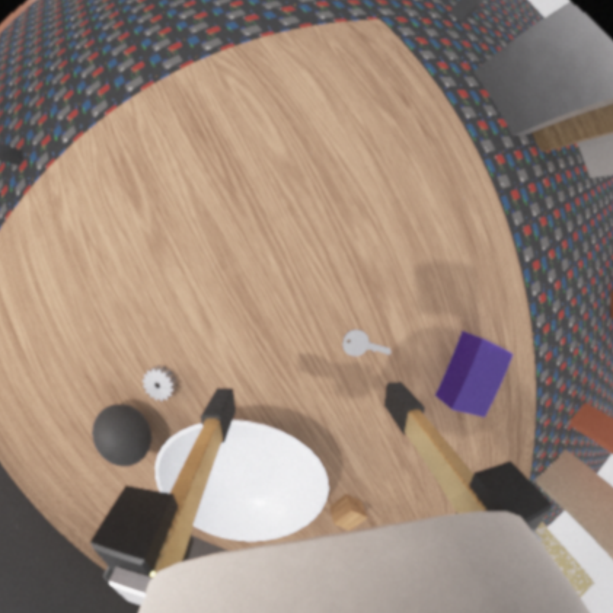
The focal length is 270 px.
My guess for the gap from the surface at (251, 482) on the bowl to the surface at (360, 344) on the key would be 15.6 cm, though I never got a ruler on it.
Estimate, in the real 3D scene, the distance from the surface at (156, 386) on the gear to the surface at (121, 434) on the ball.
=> 6 cm.
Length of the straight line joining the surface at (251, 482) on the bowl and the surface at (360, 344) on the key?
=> 20.4 cm.
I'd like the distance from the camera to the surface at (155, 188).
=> 21.6 cm.
